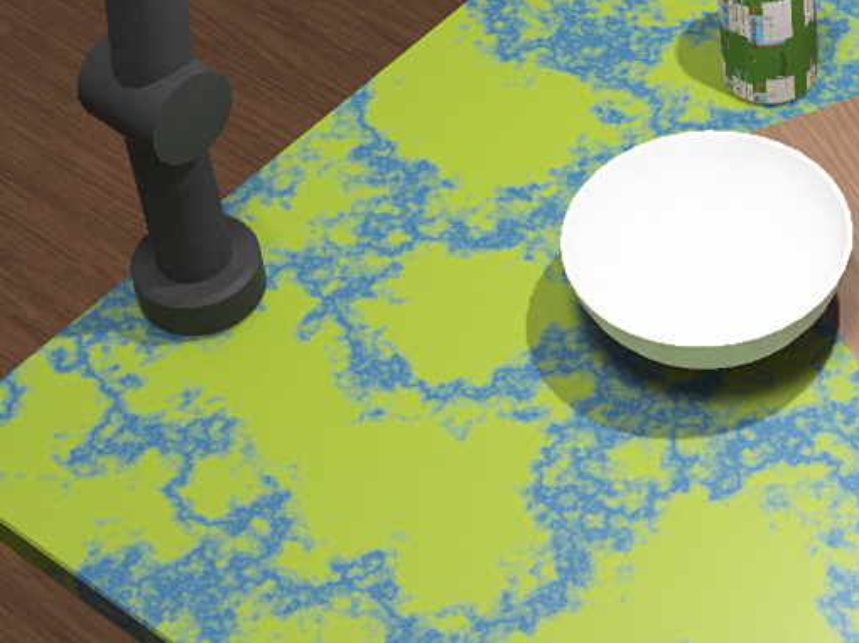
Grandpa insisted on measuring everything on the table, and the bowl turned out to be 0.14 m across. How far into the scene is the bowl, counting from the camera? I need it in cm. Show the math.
Actual size = 14.0 cm (given)
Edges: (562, 250), (849, 250)
Apparent size = 849 - 562 = 287 px
Focal length ≈ 3110 px
Depth = focal length × actual size / apparent size = 3110 × 14.0 / 287 = 151.7 cm
